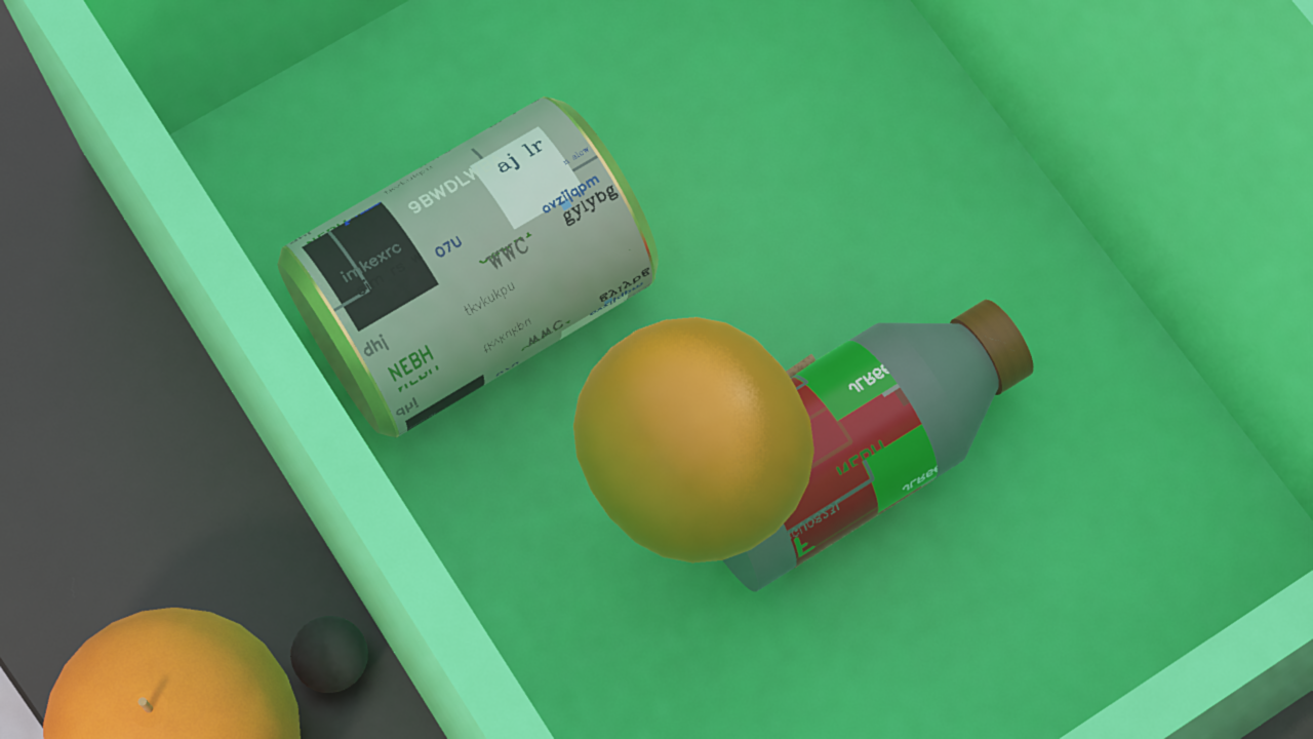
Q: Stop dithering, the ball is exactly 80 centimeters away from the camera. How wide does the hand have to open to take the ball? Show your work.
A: Depth ≈ 80.0 cm (as stated)
Edges: (290, 654), (367, 654)
Size in pixels = 367 - 290 = 77 px
Focal length ≈ 2430 px
Real size = depth × size in pixels / focal length = 80.0 × 77 / 2430 = 2.5 cm
